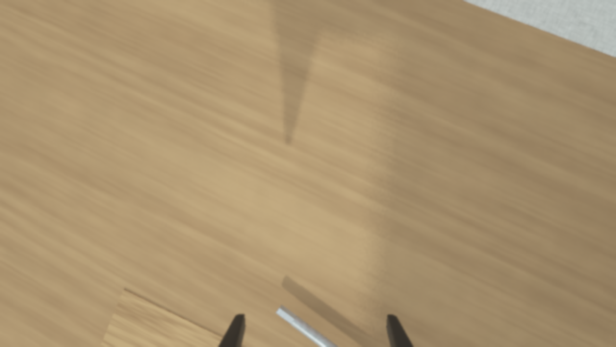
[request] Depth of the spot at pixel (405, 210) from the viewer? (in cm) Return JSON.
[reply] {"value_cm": 22}
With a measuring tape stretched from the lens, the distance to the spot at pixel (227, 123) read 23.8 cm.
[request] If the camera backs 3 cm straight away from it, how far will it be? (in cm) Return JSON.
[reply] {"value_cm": 26.8}
